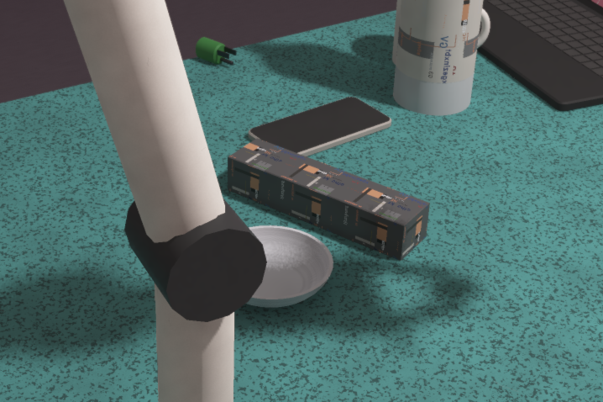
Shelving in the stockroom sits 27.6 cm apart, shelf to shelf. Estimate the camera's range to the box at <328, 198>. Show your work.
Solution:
Physical span ~ 5.7 cm
Edges: (316, 225), (337, 168)
Span in the image = sqrt((337 - 316)**2 + (225 - 168)**2) = 61 px
Focal length ~ 1100 px
Distance = focal length * physical span / span in the image = 1100 * 5.7 / 61 = 102.8 cm
